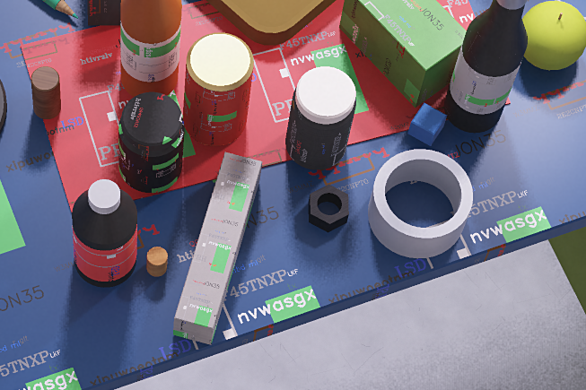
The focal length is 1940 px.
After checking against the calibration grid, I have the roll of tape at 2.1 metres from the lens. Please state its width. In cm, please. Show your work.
Depth = 210.0 cm (given)
Opposite edges: (373, 190), (467, 217)
Apparent span = √((467 − 373)² + (217 − 190)²) = 98 px
Actual span = depth × apparent span ÷ focal length = 210.0 × 98 ÷ 1940 = 10.6 cm
